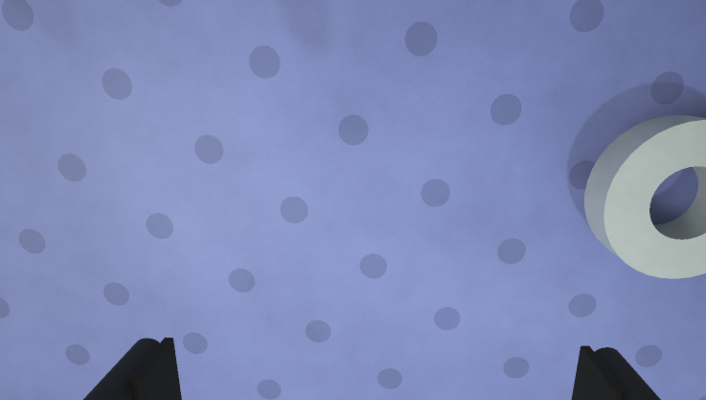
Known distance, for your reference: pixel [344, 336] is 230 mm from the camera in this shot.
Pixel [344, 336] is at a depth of 230 mm.
